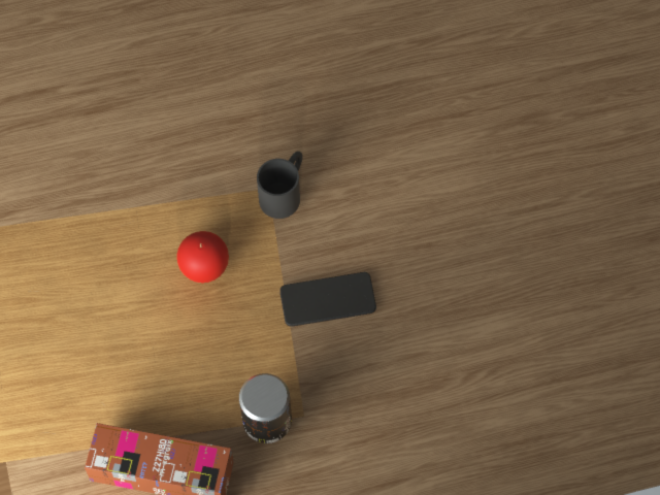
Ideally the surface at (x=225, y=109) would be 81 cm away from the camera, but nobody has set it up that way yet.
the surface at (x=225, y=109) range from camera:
285 cm
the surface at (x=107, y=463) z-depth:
253 cm
